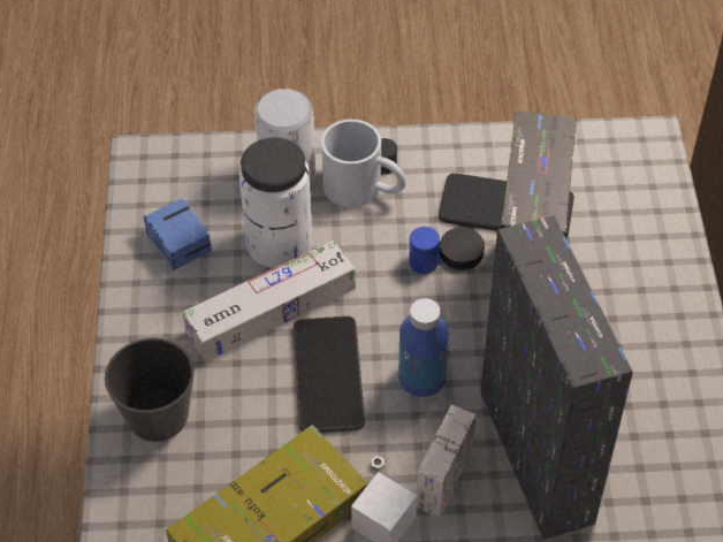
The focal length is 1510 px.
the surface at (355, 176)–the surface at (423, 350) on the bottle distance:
0.27 metres.
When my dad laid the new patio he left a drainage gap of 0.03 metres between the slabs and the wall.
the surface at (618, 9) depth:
2.84 metres.
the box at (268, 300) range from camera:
1.64 metres.
